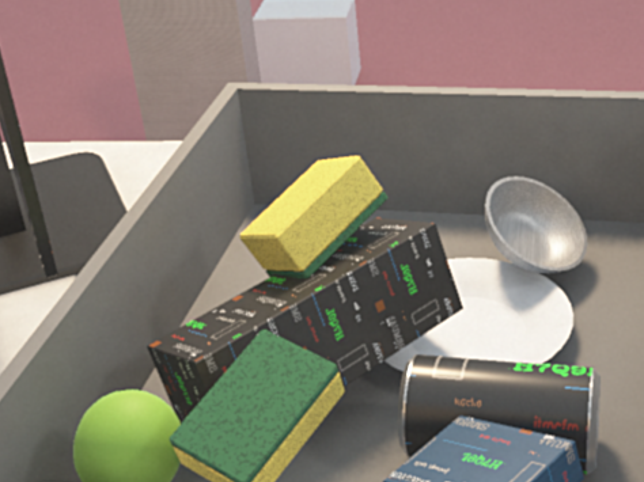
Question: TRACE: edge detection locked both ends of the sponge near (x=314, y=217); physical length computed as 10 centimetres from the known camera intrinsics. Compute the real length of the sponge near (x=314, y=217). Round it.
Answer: It's 10 centimetres.

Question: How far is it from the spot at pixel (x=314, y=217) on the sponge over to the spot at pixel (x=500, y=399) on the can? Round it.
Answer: Straight line: 18 centimetres.

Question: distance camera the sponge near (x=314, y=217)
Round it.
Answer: The depth is 77 centimetres.

